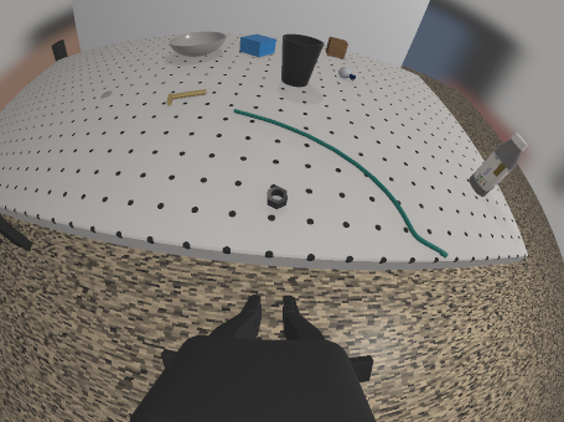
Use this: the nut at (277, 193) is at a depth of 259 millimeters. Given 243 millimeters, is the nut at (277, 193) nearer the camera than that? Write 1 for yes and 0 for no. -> 0
